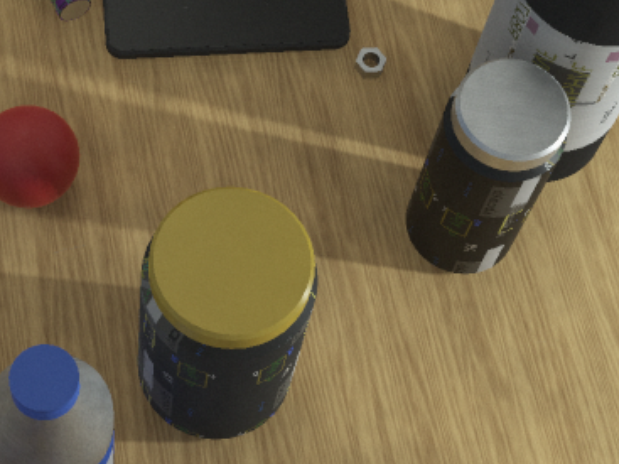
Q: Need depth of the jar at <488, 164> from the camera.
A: 796 millimeters
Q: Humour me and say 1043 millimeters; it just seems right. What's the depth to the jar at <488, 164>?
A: 796 millimeters
